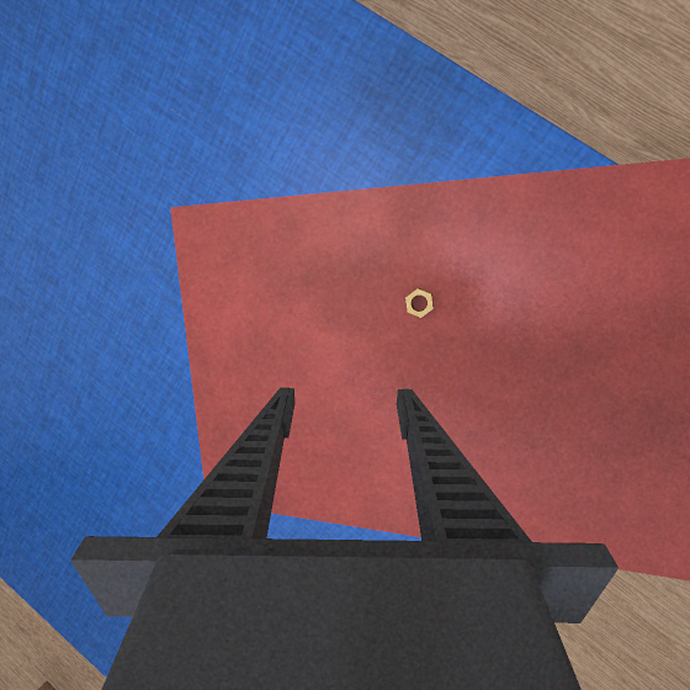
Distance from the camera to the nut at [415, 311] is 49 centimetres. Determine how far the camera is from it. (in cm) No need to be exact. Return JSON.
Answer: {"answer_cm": 49}
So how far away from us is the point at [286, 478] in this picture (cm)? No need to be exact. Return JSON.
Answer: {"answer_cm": 62}
